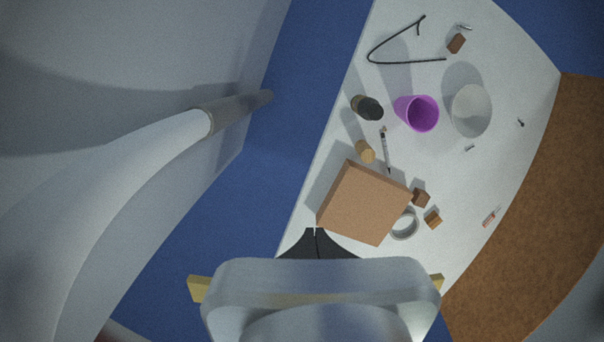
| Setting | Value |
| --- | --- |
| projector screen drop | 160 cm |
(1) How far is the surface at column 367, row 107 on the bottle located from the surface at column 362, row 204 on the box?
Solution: Approximately 24.9 cm
